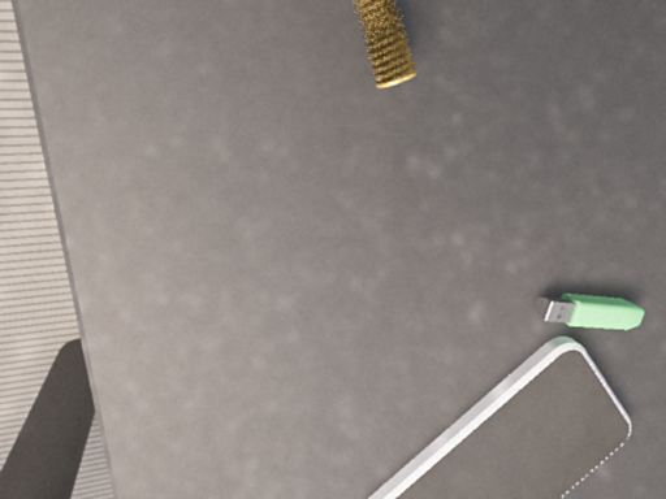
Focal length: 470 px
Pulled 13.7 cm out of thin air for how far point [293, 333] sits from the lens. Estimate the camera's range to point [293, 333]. 16.1 cm
